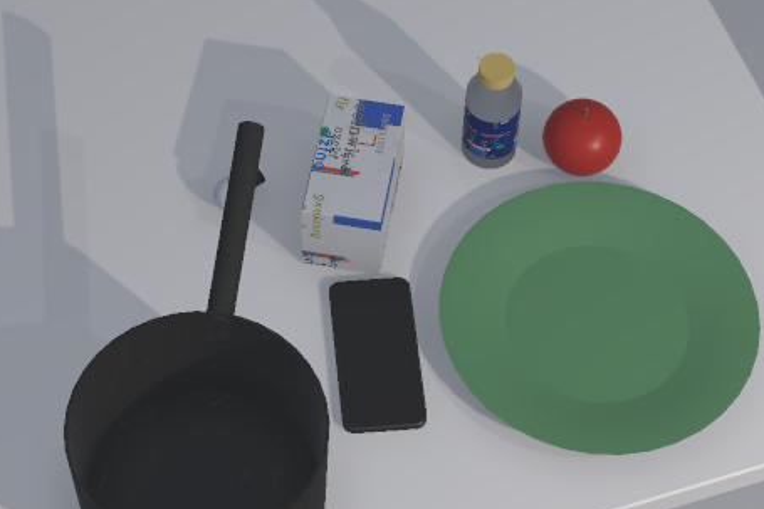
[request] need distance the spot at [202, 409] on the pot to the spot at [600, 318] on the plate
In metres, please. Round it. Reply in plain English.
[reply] Close to 0.3 m.
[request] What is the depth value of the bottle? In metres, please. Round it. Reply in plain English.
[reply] That's 1.8 m.
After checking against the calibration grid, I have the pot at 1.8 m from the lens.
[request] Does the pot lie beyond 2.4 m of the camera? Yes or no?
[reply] no
